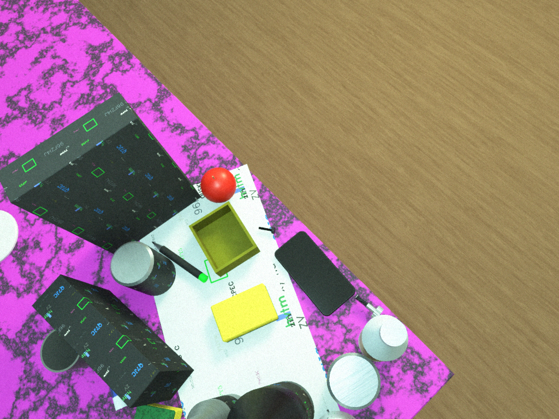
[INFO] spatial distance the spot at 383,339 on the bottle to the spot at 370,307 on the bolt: 8.8 inches
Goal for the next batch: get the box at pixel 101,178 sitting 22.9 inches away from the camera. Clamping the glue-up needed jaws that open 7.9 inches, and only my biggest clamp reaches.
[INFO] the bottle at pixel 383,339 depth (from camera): 19.7 inches
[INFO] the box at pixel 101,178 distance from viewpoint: 24.6 inches
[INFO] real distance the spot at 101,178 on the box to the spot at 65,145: 2.8 inches
